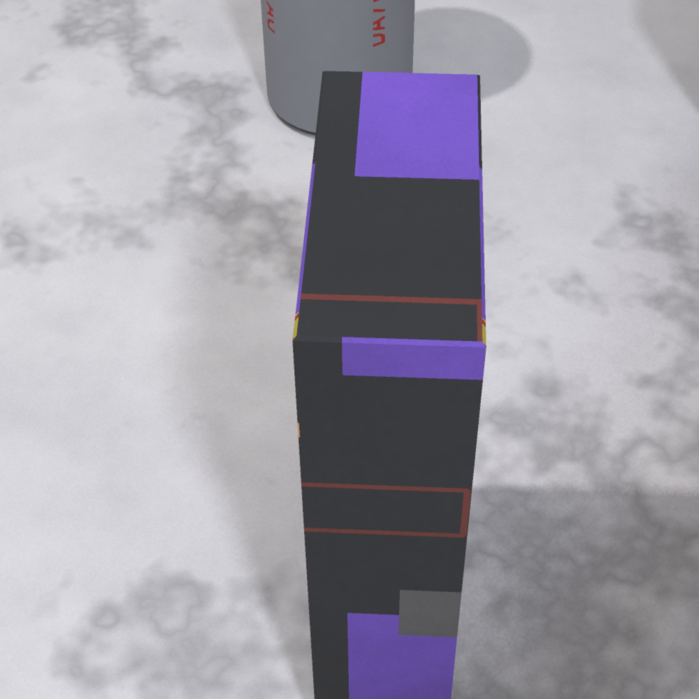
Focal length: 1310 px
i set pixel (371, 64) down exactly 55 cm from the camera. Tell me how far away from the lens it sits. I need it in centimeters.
The range from the camera to pixel (371, 64) is 55 cm.
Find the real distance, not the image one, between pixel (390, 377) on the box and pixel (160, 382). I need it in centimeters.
The 3D distance between pixel (390, 377) on the box and pixel (160, 382) comes to 23 cm.
